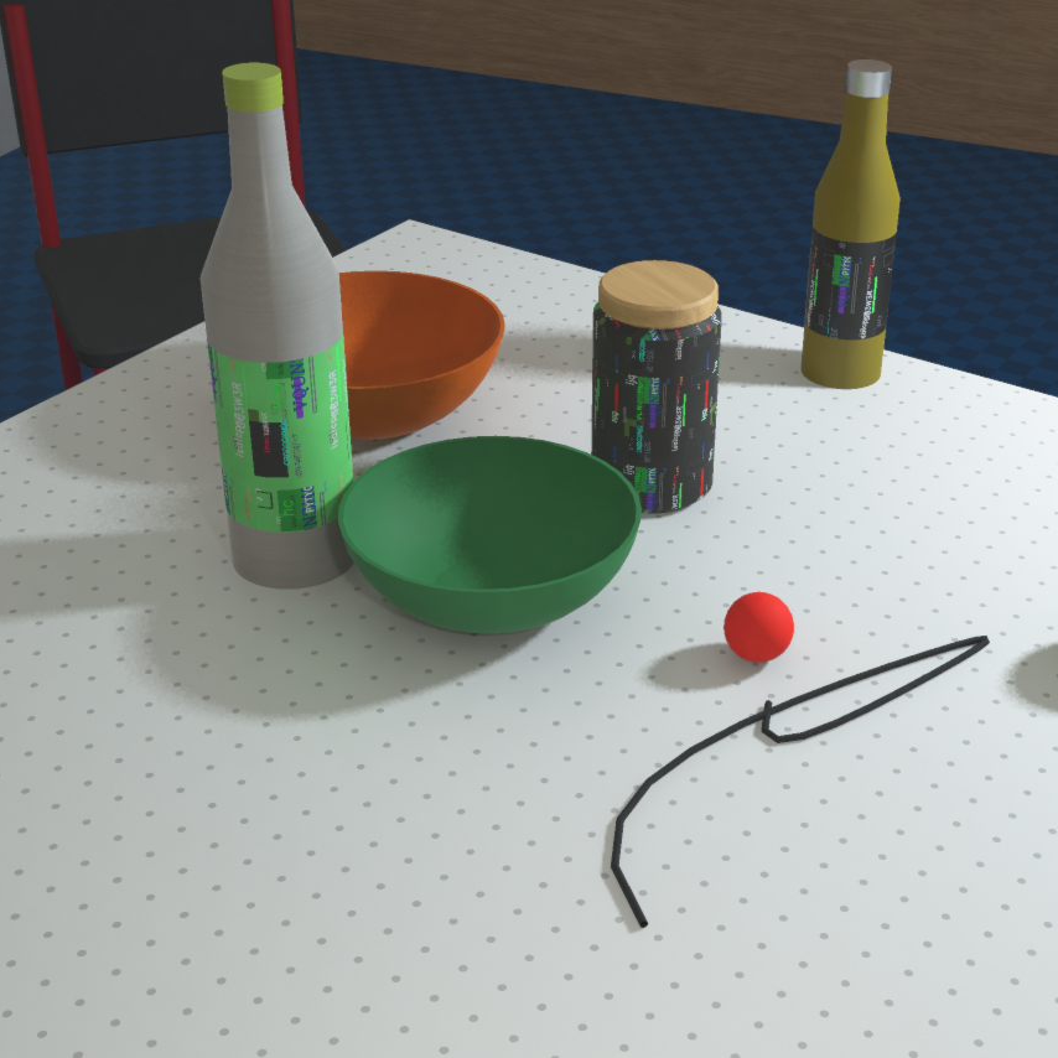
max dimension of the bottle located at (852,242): 24 cm.
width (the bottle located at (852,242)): 6 cm.
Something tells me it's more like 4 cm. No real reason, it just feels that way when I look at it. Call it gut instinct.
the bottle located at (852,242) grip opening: 6 cm.
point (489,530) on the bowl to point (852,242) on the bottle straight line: 34 cm.
